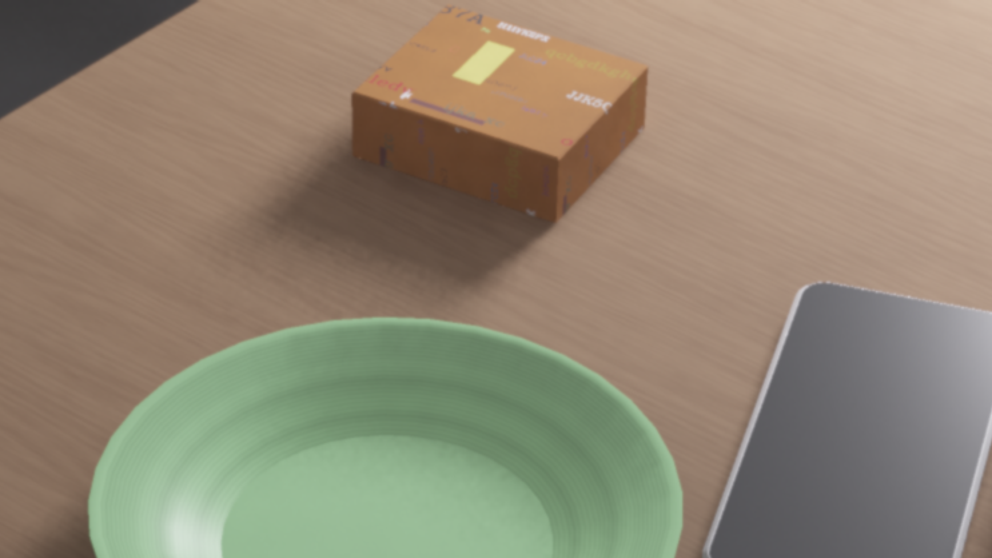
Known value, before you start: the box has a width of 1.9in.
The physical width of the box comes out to 1.9in.
